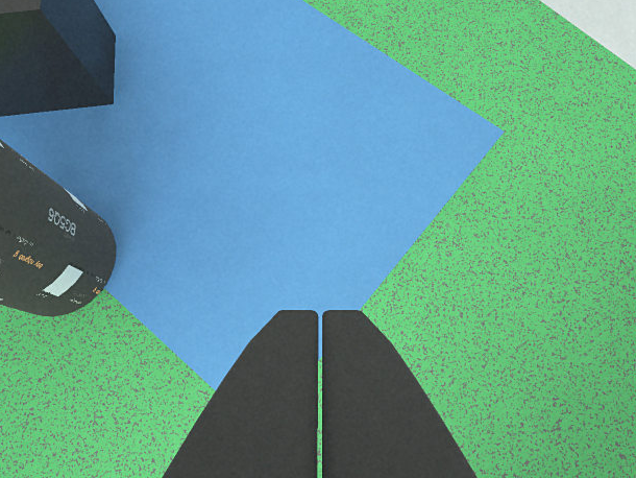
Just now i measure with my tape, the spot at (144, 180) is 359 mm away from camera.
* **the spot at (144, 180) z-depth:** 359 mm
